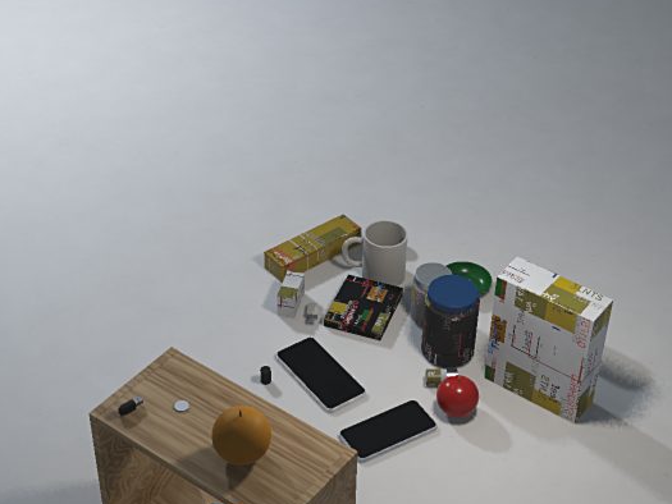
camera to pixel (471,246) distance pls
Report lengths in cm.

228cm.

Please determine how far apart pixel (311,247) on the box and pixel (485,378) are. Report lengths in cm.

40cm.

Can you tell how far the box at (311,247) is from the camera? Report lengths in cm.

221cm.

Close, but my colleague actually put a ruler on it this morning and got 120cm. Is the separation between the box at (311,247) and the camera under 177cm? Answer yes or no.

Yes.

